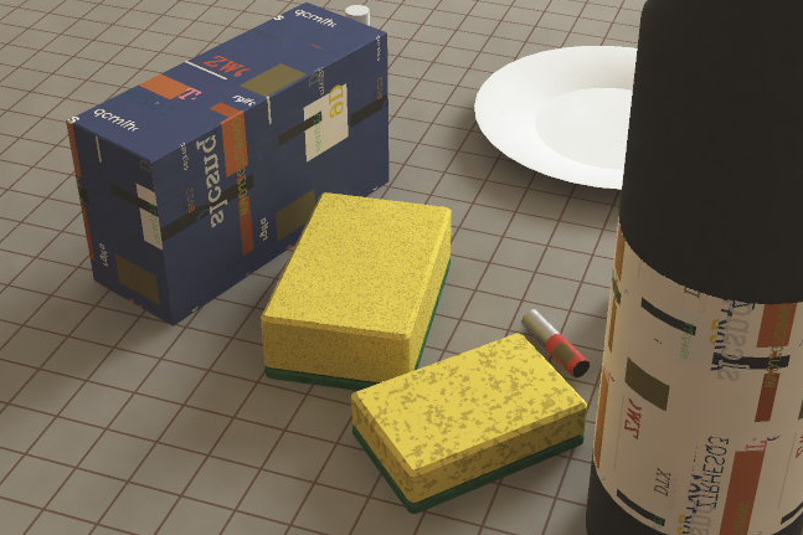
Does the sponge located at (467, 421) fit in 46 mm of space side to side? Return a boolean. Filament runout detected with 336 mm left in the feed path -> false
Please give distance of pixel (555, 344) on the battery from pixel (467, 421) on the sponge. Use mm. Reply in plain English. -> Close to 84 mm.
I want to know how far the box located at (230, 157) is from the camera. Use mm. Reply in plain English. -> About 634 mm.
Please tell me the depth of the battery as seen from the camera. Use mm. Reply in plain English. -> 630 mm or so.
